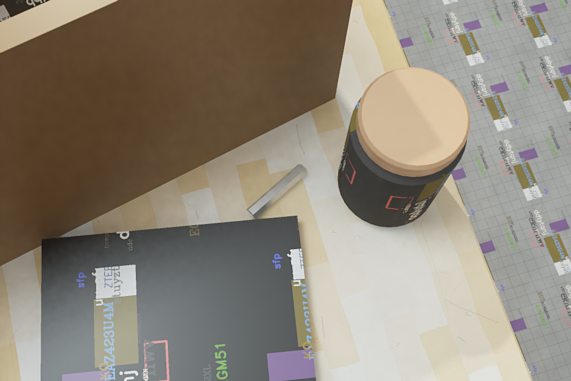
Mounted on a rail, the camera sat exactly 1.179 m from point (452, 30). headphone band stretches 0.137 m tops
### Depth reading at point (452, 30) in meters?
1.179 m.

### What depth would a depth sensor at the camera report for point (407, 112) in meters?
0.324 m.

